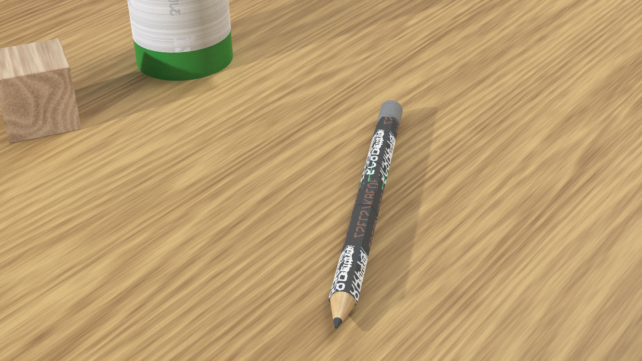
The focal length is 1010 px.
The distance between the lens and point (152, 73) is 488 mm.
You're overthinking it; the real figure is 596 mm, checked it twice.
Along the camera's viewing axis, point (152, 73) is 596 mm out.
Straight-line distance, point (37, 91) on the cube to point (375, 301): 224 mm.
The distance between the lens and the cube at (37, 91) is 527 mm.
